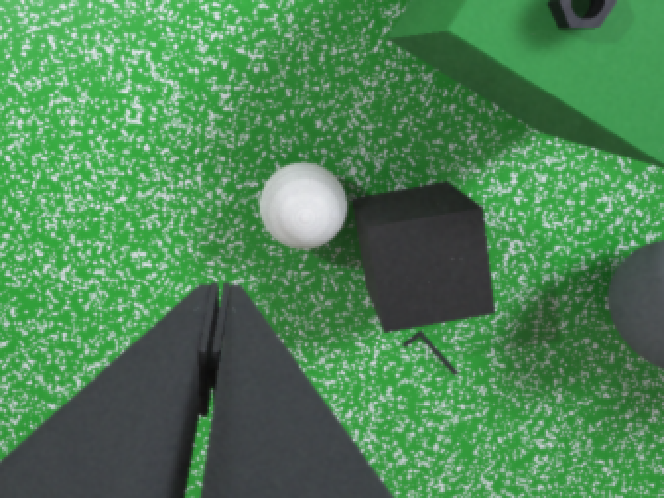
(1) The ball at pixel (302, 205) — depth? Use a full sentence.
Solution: The ball at pixel (302, 205) is at a depth of 25.4 centimetres.
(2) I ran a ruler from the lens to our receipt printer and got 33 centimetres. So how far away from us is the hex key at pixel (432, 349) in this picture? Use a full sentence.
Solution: The z-distance from the camera to the hex key at pixel (432, 349) is 33.2 centimetres.
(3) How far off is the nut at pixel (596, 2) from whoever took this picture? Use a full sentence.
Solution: The nut at pixel (596, 2) sits 18 centimetres from the camera.
